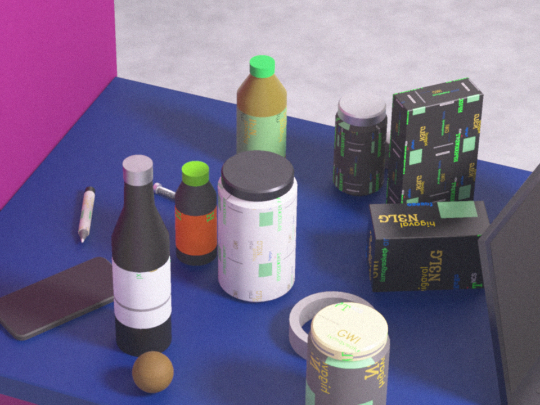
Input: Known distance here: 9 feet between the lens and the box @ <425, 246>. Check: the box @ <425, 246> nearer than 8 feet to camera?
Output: Nope.
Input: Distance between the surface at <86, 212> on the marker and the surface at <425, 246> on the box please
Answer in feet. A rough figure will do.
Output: 2
